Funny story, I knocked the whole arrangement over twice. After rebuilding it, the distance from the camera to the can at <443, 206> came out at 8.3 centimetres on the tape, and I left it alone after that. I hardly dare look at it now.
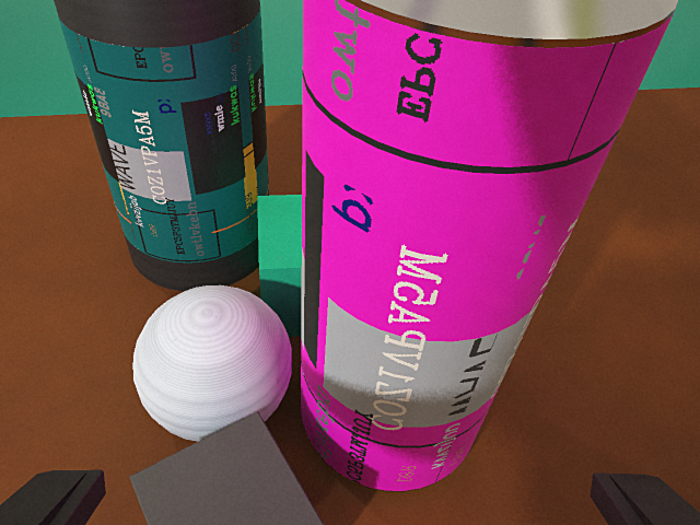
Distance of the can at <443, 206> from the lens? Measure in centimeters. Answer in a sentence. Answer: The distance between the lens and the can at <443, 206> is 8.3 centimetres.
